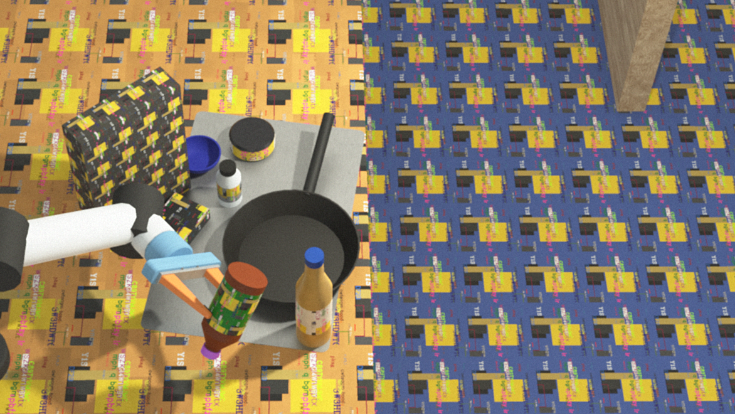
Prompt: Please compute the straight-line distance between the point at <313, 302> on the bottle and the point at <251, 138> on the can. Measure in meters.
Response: approximately 0.45 m

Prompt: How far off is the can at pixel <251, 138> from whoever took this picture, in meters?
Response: approximately 2.58 m

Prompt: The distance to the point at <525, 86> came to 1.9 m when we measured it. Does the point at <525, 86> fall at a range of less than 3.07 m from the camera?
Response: yes

